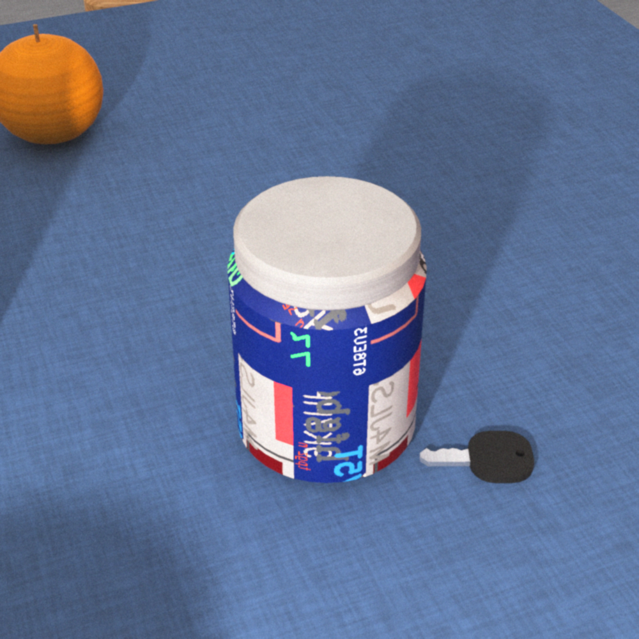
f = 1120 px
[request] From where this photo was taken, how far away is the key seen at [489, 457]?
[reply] The camera sees the key seen at [489, 457] at a depth of 474 mm.
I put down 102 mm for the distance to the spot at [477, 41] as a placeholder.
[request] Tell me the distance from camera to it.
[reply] The depth of the spot at [477, 41] is 792 mm.
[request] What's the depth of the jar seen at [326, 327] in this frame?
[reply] The jar seen at [326, 327] is at a depth of 408 mm.
